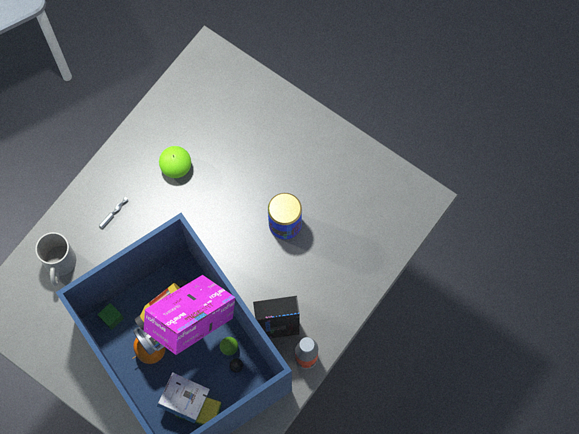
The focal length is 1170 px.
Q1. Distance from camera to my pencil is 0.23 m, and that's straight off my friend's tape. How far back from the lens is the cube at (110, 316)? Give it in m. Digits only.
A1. 2.51

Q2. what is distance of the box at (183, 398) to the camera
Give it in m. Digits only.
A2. 2.43

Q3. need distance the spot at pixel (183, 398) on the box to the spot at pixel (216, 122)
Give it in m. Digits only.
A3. 0.66

